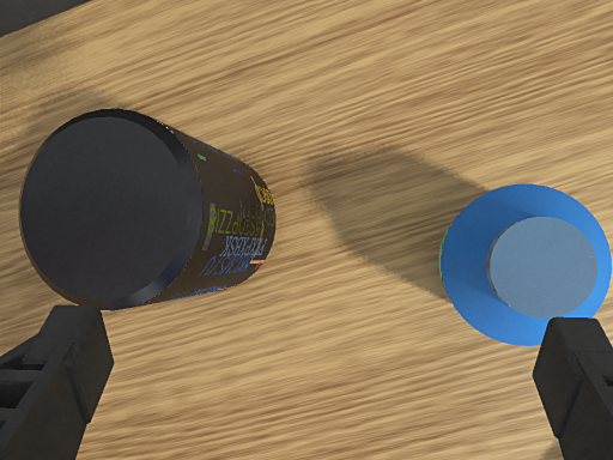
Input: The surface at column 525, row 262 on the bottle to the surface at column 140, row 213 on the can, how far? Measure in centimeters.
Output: around 12.9 cm
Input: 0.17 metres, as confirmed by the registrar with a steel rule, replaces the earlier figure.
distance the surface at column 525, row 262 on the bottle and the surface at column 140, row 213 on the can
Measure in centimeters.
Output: 17 cm
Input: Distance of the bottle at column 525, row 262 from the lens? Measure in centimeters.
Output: around 23.2 cm
